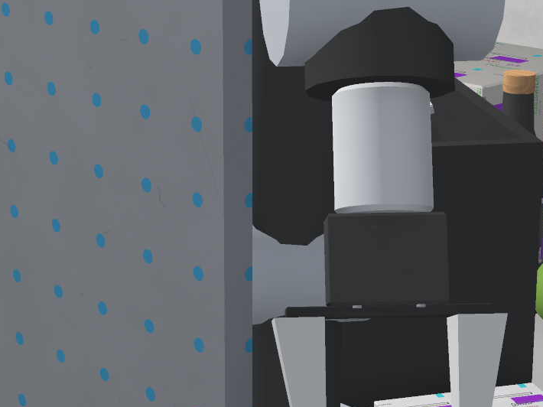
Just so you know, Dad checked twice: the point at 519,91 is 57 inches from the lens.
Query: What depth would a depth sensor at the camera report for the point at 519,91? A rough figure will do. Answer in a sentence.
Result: I'll go with the given 57 inches.
